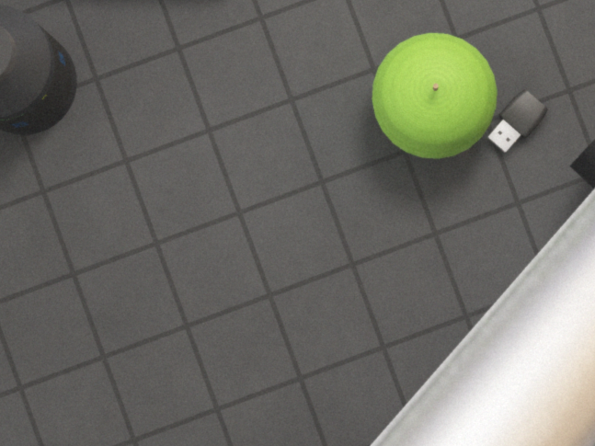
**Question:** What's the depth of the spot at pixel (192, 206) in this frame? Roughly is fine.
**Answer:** 102 cm

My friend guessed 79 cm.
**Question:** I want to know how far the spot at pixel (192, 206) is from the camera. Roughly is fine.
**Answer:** 102 cm

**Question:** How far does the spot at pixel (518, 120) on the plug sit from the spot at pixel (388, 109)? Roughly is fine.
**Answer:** 8 cm

